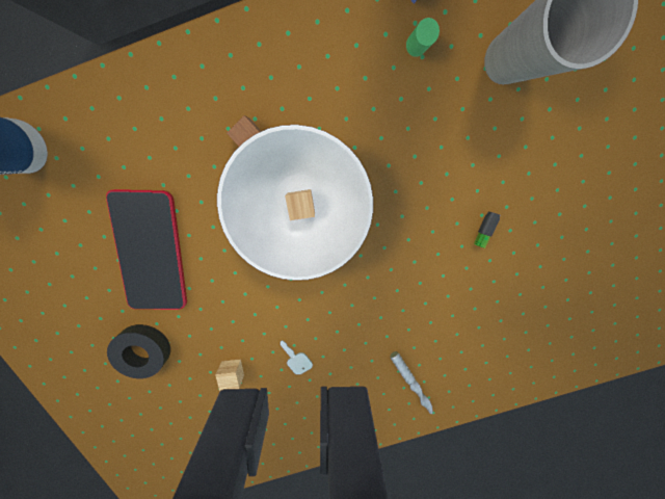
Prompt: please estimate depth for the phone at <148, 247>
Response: 32.9 cm

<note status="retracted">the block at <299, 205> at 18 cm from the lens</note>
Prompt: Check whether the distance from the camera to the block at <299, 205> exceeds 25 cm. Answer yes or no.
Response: yes

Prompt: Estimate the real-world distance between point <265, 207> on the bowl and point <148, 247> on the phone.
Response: 14.2 cm

